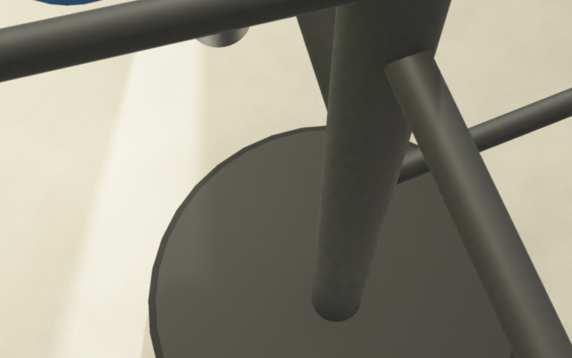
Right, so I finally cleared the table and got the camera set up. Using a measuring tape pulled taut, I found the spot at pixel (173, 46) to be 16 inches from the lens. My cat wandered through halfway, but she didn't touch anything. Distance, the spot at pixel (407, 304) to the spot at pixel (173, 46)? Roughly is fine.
around 5 inches

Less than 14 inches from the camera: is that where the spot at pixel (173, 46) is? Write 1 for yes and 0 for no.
0

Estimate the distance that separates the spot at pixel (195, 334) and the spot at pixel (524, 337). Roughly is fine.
around 9 inches

